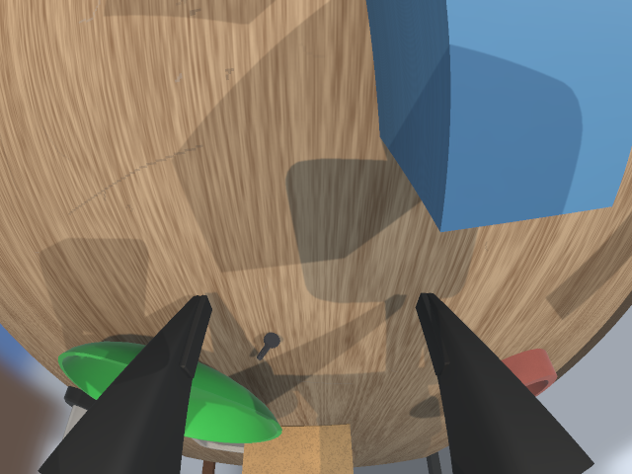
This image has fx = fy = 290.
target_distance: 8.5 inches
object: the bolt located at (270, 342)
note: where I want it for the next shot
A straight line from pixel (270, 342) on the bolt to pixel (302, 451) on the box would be 6.6 inches long.
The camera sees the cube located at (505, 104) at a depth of 1 inch.
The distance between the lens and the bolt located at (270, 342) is 4.5 inches.
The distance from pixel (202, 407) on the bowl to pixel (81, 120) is 8 inches.
